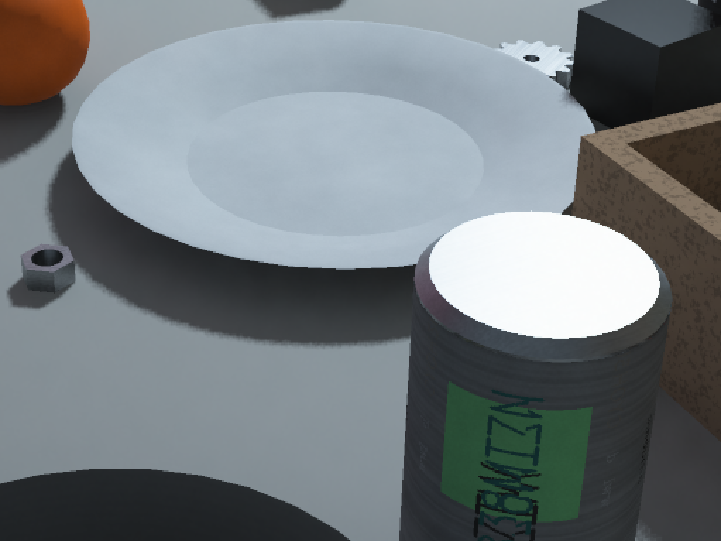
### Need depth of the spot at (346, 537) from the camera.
In camera coordinates, the spot at (346, 537) has a depth of 48.7 cm.

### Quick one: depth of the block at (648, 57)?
The depth of the block at (648, 57) is 71.8 cm.

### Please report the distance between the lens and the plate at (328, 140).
The plate at (328, 140) has a depth from the camera of 72.6 cm.

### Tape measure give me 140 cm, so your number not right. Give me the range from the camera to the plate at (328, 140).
Seen from the camera, the plate at (328, 140) lies at a depth of 140 cm.

